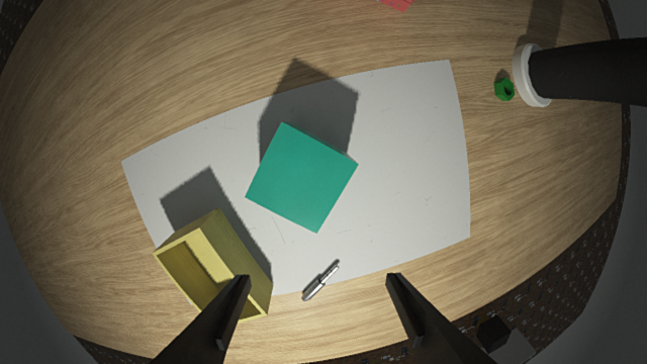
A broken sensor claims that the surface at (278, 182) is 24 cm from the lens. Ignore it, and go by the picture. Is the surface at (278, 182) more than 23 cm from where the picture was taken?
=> no
